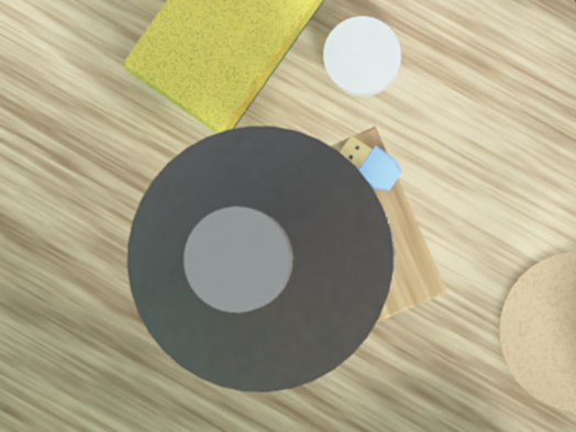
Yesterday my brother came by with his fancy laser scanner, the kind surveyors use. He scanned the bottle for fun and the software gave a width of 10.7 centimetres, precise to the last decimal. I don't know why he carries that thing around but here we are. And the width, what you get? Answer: 10.7 centimetres
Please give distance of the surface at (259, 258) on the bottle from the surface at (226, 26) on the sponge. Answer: 57.7 centimetres
